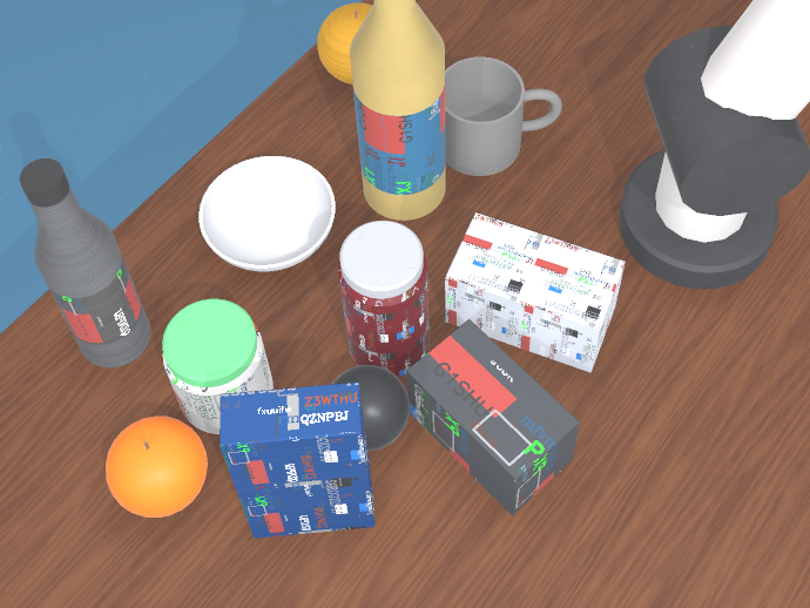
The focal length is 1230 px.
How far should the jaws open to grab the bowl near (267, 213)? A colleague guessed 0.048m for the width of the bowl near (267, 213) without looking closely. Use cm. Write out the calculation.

Depth ≈ 108.7 cm
Endpoints: (198, 213), (333, 213)
Span in the image = 333 - 198 = 135 px
Real span = depth · span in the image / focal length = 108.7 · 135 / 1230 = 11.9 cm
